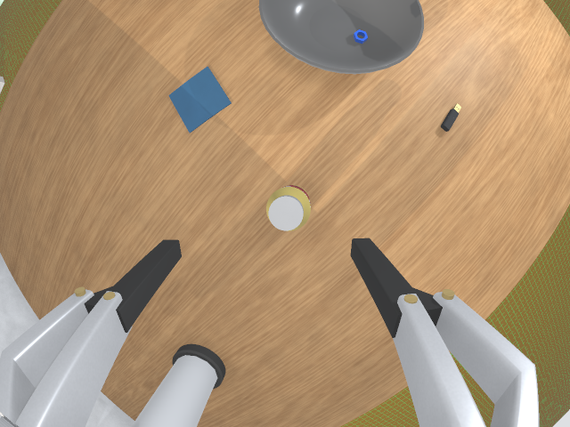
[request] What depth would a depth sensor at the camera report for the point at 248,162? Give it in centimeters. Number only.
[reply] 31.5
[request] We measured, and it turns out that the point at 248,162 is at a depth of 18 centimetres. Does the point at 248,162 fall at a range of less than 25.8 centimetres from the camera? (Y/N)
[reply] Y
